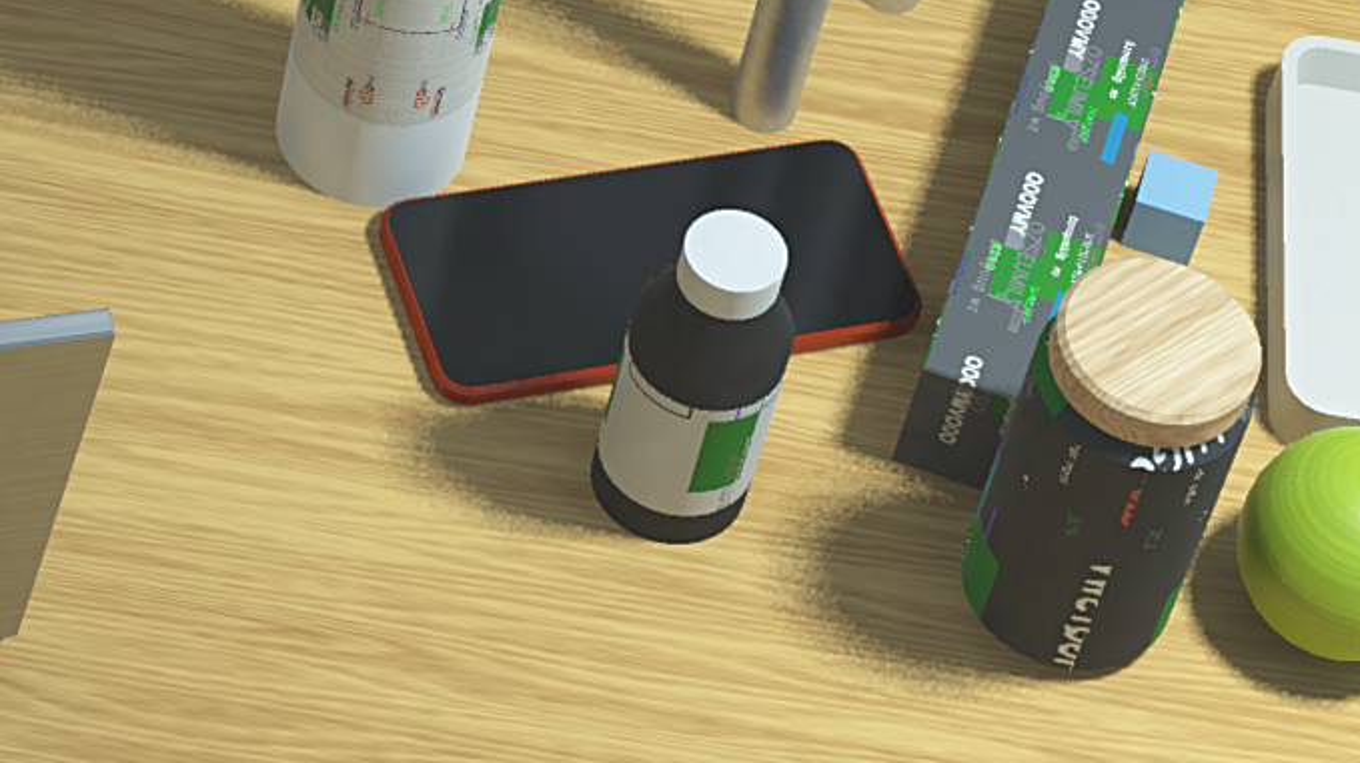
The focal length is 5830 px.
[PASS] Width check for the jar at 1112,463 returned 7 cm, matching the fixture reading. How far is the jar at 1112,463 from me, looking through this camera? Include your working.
True size ≈ 7.0 cm (your figure)
Edge pixels: (1007, 422), (1213, 504)
Size in pixels = √((1213 - 1007)² + (504 - 422)²) = 222 px
Depth = focal length × true size / size in pixels = 5830 × 7.0 / 222 = 183.8 cm
